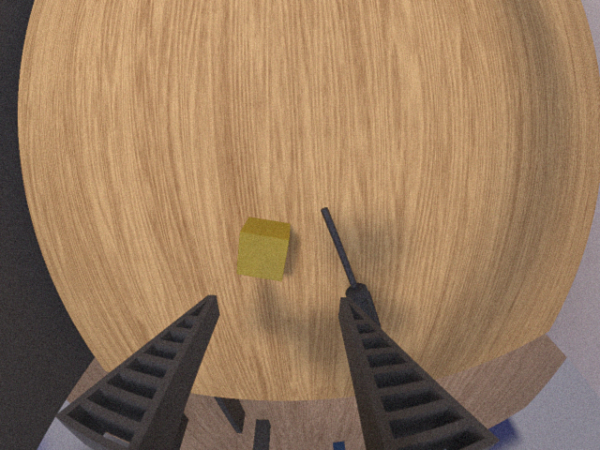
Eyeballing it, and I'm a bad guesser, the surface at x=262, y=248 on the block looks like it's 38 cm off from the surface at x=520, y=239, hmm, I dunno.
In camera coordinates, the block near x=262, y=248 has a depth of 18 cm.
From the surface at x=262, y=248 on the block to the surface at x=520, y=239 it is 31 cm.
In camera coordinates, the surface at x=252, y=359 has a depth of 27 cm.
